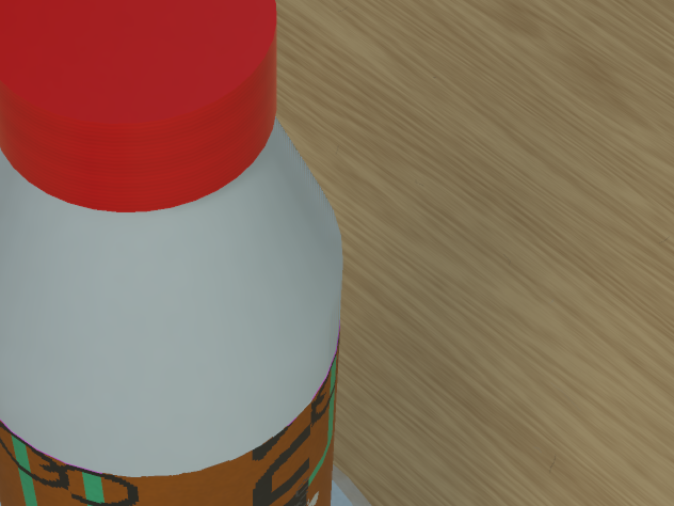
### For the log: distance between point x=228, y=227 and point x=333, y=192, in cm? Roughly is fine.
Close to 43 cm.

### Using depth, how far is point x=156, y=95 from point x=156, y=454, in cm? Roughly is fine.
roughly 5 cm

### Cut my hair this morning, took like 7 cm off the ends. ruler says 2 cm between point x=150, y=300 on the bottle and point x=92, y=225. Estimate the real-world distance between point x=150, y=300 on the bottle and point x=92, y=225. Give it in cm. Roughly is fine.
It comes to 2 cm.

